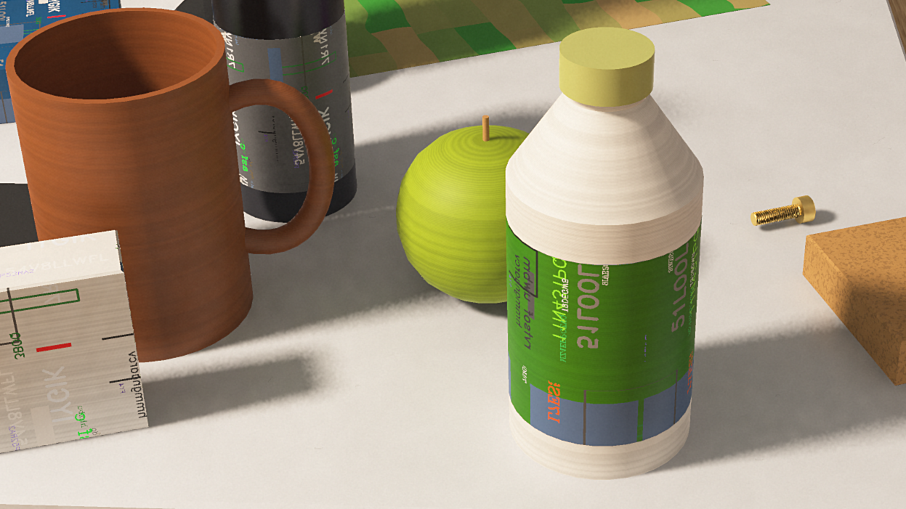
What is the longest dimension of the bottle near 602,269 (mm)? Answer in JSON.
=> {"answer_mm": 156}
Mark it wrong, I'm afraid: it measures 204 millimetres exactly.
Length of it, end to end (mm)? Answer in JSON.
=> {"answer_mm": 204}
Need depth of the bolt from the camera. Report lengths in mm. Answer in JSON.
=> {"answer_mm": 931}
